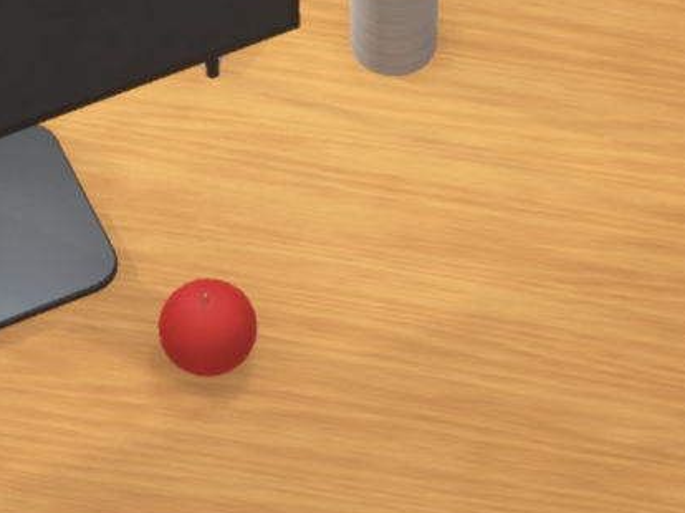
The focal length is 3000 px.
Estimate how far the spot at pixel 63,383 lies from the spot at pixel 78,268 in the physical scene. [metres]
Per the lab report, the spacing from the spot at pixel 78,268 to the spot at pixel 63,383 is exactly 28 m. I think there's been a mix-up: it looks like 0.1 m, not 28 m.
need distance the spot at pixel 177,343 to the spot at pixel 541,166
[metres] About 0.35 m.
